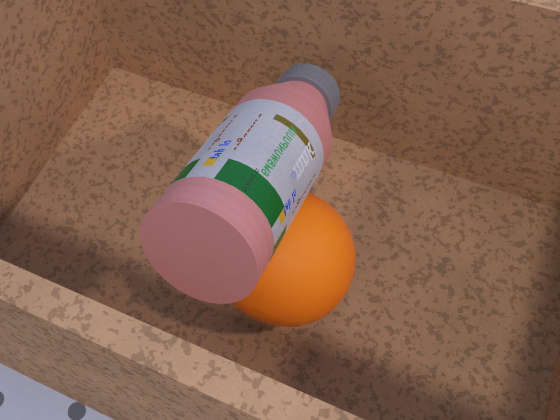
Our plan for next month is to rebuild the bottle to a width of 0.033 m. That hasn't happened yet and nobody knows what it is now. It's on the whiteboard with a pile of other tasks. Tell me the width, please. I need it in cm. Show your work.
Depth ≈ 24.8 cm
Endpoints: (205, 142), (295, 215)
Size in pixels = √((295 - 205)² + (215 - 142)²) = 116 px
Focal length ≈ 680 px
Physical size = depth × size in pixels / focal length = 24.8 × 116 / 680 = 4.2 cm
